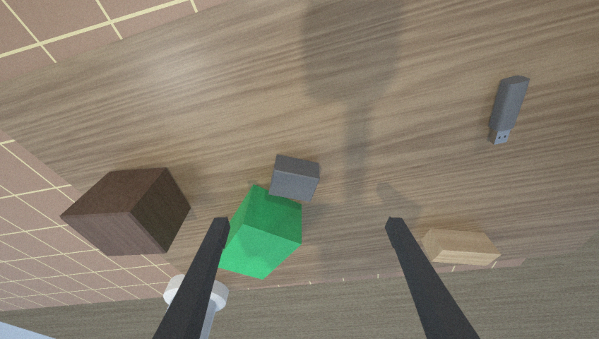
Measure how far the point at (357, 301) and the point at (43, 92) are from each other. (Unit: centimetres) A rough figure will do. 267 cm
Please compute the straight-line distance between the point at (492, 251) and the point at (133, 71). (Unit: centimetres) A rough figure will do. 35 cm
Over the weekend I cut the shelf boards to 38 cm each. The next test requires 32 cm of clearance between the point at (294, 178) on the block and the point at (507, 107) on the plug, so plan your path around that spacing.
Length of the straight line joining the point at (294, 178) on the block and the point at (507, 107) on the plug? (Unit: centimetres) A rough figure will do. 15 cm
